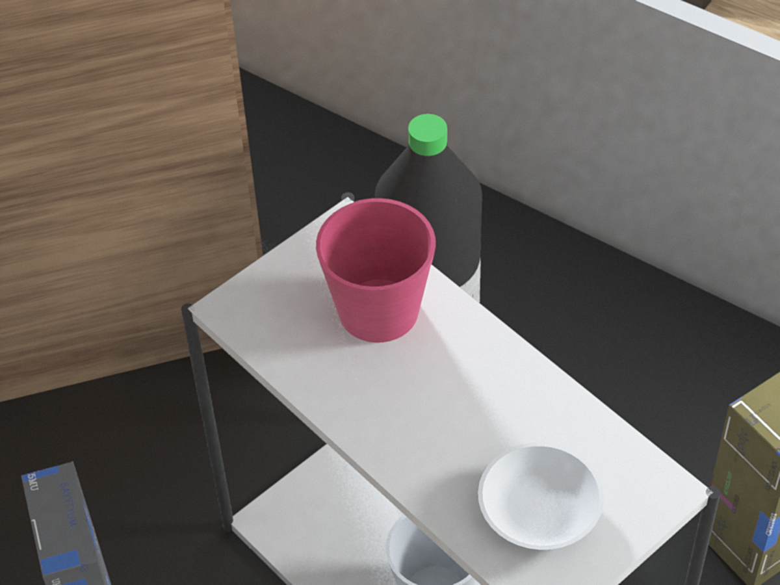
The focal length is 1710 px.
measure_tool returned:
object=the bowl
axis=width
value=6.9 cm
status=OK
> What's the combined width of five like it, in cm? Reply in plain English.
Going by the figure you gave, it's 34.5 cm.
